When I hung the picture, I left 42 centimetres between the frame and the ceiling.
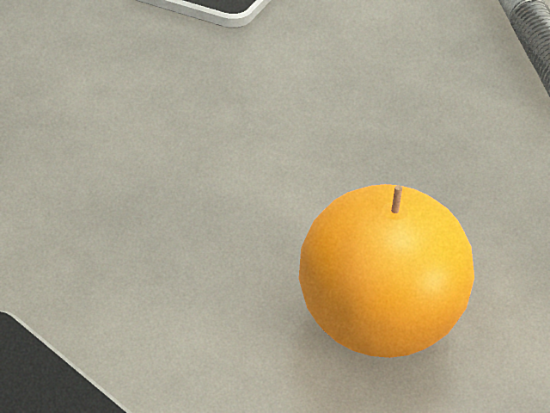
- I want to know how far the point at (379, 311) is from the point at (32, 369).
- 11.7 centimetres
